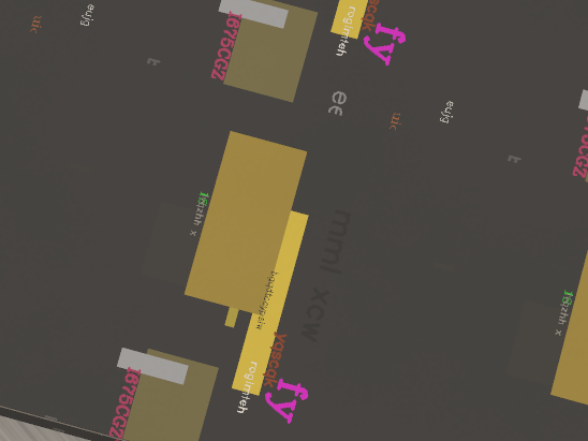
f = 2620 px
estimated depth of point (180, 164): 0.48 m
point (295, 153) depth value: 0.48 m
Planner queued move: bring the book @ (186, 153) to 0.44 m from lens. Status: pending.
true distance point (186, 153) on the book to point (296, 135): 0.02 m
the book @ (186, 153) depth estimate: 0.48 m
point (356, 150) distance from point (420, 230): 0.02 m
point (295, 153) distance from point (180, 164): 0.02 m
